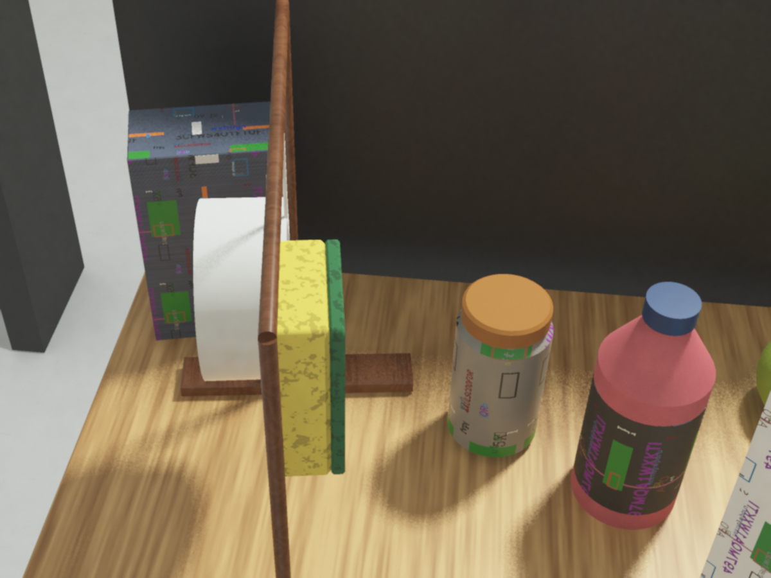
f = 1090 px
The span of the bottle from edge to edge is 6.5 centimetres.
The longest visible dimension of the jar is 12.3 centimetres.
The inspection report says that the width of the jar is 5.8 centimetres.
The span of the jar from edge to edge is 5.8 centimetres.
